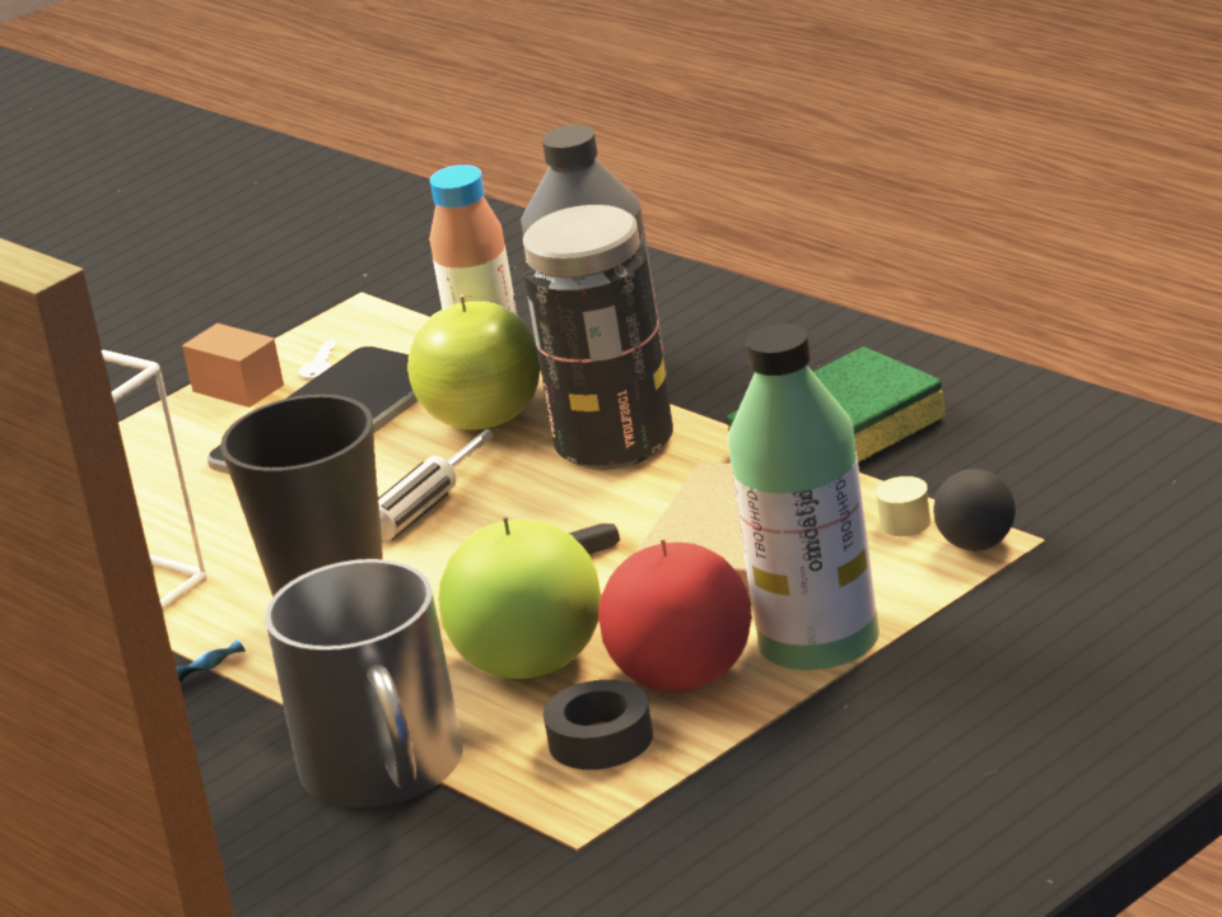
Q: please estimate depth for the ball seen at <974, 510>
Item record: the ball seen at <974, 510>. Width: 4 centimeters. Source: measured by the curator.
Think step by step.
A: Physical size ≈ 4.0 cm (given)
Opposite edges: (945, 481), (1002, 538)
Apparent size = √((1002 - 945)² + (538 - 481)²) = 81 px
Focal length ≈ 3860 px
Depth = focal length · physical size / apparent size = 3860 · 4.0 / 81 = 190.6 cm
